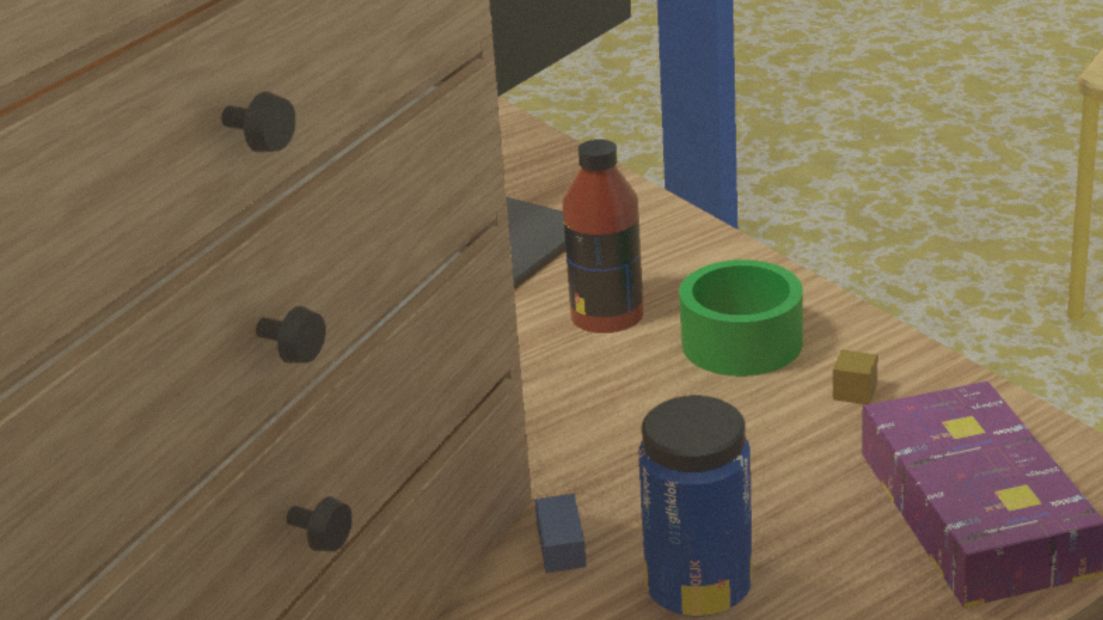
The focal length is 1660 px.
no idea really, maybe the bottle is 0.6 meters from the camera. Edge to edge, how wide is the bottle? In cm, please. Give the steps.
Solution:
Depth ≈ 129.3 cm
Opposite edges: (564, 238), (640, 233)
Size in the image = √((640 - 564)² + (238 - 233)²) = 76 px
True size = depth · size in the image / focal length = 129.3 · 76 / 1660 = 5.9 cm
